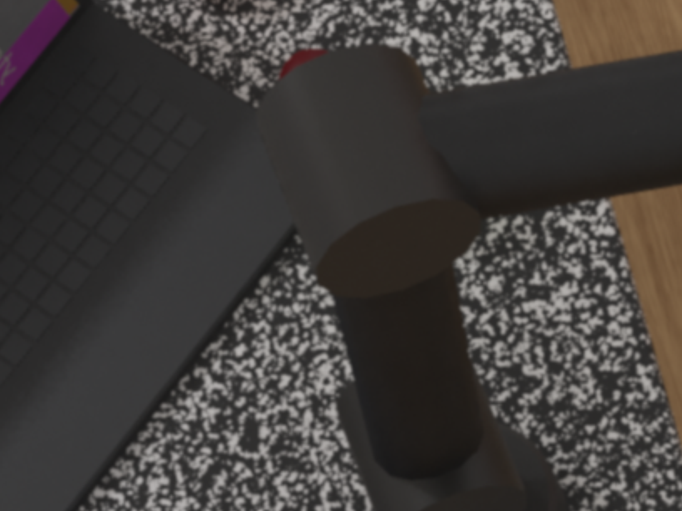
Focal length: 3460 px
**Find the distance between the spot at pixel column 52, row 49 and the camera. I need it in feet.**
roughly 7.2ft

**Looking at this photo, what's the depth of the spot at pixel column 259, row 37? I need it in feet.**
roughly 7.1ft

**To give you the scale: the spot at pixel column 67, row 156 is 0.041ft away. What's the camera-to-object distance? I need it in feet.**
I think there's been a mix-up: it looks like 7.1ft, not 0.041ft.

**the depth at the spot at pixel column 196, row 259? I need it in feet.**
roughly 6.9ft

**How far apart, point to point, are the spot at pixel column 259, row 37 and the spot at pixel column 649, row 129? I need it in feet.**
roughly 2ft

